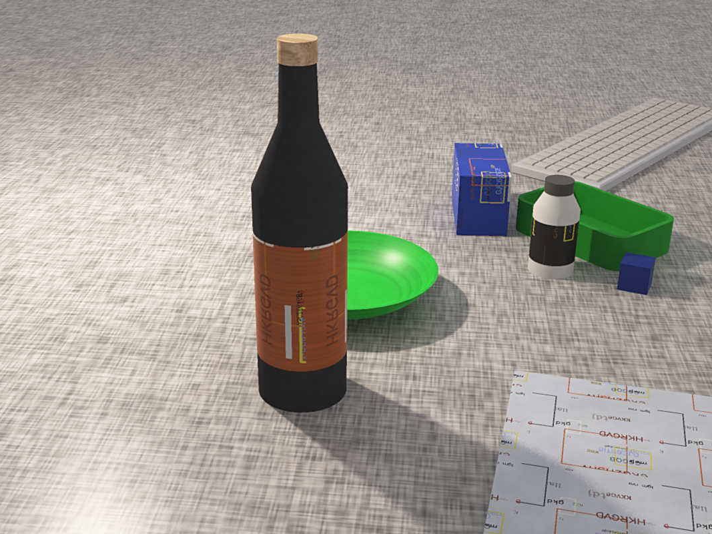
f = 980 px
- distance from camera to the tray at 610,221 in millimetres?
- around 1169 mm
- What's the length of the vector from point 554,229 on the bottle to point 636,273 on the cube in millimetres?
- around 92 mm
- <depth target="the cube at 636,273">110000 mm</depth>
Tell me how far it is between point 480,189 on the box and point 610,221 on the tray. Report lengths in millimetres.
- around 170 mm
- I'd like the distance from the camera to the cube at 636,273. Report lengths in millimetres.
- About 1008 mm, going by the photo. Is 110000 mm a typo?
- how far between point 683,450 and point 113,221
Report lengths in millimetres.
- around 715 mm
